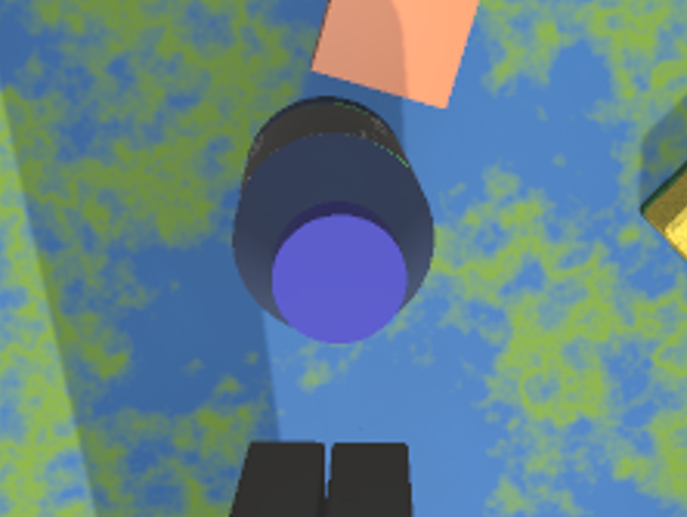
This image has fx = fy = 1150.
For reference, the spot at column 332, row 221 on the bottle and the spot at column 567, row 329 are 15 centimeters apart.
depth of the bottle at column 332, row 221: 25 centimeters
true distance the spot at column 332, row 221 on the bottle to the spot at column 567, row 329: 15 centimeters
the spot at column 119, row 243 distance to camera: 36 centimeters
